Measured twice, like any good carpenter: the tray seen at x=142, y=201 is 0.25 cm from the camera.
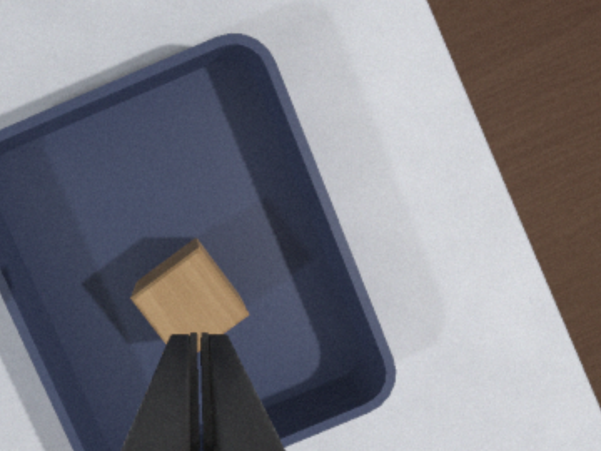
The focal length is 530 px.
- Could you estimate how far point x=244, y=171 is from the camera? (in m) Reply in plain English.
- 0.26 meters.
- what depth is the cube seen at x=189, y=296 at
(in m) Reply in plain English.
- It's 0.23 meters away.
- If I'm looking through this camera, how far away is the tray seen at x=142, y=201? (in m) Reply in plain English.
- 0.25 cm can't be right. It looks like about 0.25 meters.
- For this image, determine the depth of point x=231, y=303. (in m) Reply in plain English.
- 0.23 meters.
